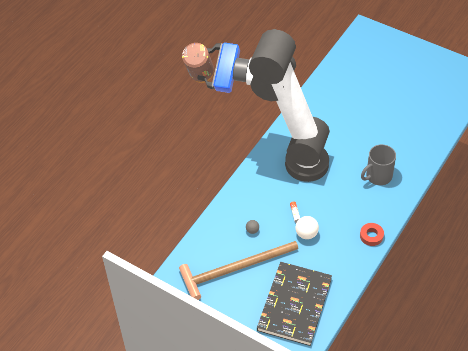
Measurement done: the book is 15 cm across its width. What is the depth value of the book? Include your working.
True span ≈ 15.0 cm, as given
Endpoints: (268, 294), (321, 311)
Span in the image = √((321 − 268)² + (311 − 294)²) = 56 px
Focal length ≈ 950 px
Distance from the camera = focal length × true span ÷ span in the image = 950 × 15.0 ÷ 56 = 254.5 cm
